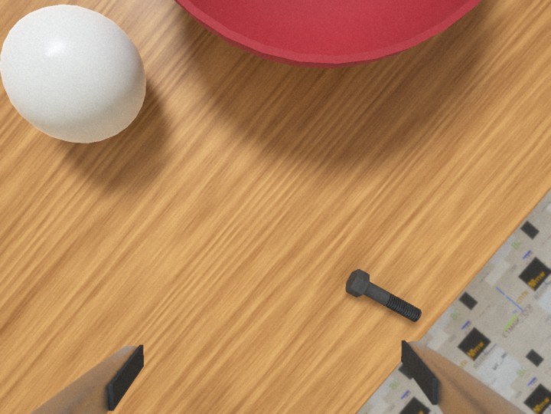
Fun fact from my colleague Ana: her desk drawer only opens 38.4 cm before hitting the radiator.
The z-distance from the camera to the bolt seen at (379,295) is 21.7 cm.
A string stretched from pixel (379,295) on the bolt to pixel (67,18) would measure 19.1 cm.
